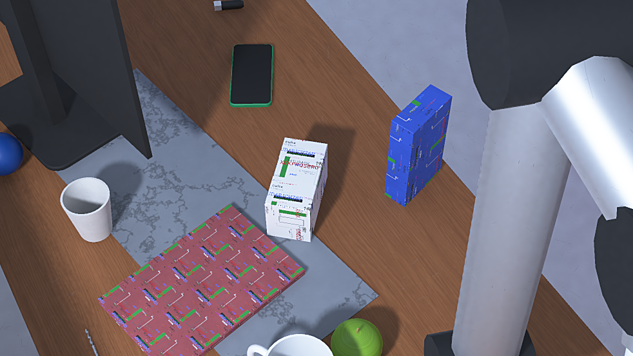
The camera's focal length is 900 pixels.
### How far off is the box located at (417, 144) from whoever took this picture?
1.25 meters

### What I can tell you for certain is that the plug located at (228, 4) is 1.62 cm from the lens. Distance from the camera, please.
It looks closer to 1.62 meters, so I'd double-check that 1.62 cm.

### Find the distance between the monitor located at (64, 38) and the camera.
1.24 meters

